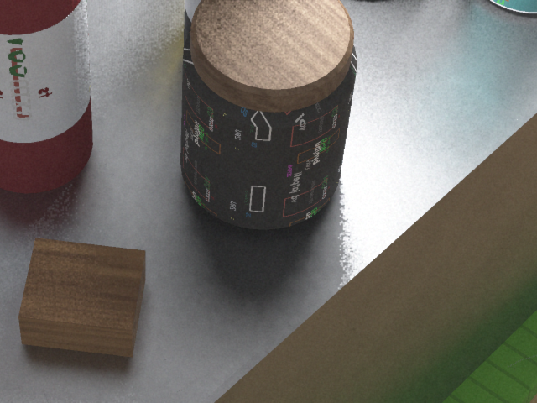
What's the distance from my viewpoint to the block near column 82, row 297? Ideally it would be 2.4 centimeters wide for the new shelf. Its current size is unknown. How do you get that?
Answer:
Real span ≈ 5.1 cm
Endpoints: (25, 290), (141, 304)
Span in the image = √((141 − 25)² + (304 − 290)²) = 117 px
Focal length ≈ 1730 px
Distance = focal length × real span / span in the image = 1730 × 5.1 / 117 = 75.4 cm
